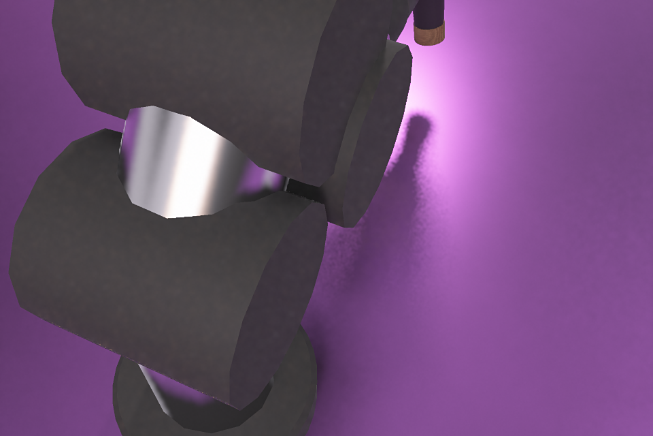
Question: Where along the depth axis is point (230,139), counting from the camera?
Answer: 25.3 cm

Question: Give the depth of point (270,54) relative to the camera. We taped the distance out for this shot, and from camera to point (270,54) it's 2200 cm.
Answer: It looks closer to 22.4 cm, so I'd double-check that 2200 cm.

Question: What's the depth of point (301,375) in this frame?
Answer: 41.4 cm

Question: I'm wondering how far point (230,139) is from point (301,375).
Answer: 21.4 cm

